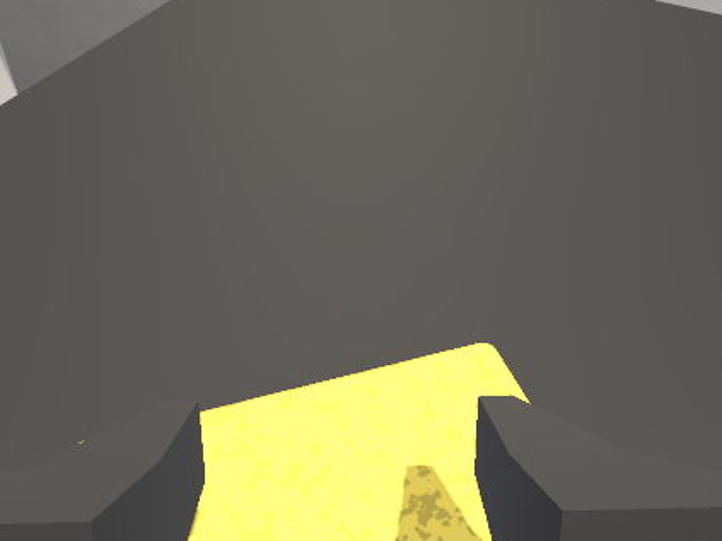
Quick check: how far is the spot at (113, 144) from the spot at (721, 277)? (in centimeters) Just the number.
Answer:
26.4
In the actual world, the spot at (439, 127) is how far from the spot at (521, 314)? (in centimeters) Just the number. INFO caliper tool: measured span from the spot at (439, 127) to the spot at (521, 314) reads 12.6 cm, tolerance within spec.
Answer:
12.6
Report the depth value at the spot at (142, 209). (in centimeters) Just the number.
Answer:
26
